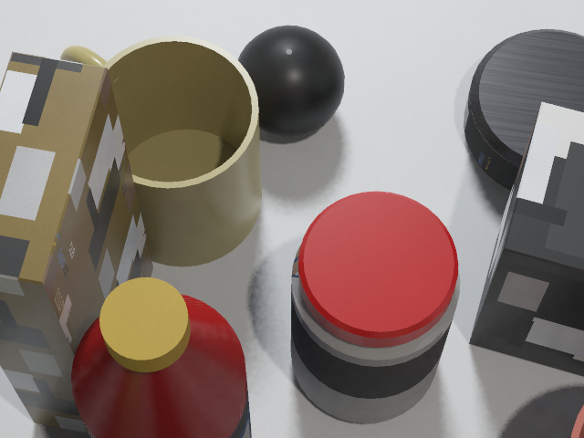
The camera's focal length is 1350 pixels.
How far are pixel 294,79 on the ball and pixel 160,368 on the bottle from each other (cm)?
23.5 centimeters.
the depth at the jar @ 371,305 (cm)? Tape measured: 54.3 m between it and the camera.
Roughly 54.3 centimeters. The 54.3 m figure must have the wrong number or unit.
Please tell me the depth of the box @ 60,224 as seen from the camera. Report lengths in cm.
47.5 centimeters.
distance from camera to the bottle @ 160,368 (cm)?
46.4 centimeters.
